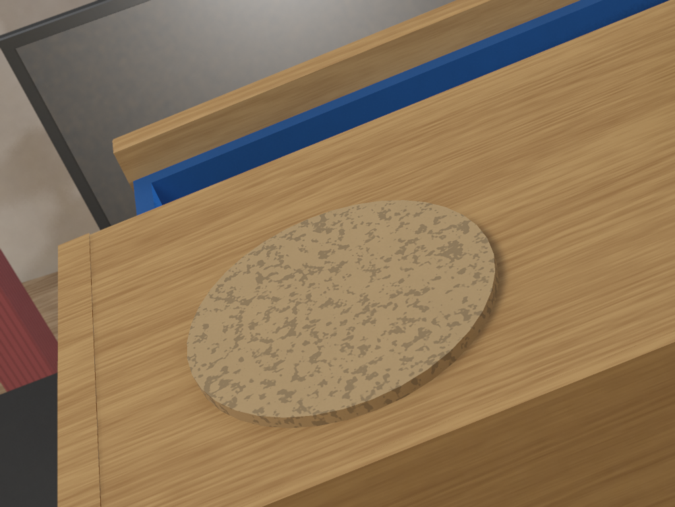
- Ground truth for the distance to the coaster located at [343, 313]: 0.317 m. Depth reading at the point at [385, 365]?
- 0.295 m
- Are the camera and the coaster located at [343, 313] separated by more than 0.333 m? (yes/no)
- No
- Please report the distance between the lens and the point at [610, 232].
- 0.313 m
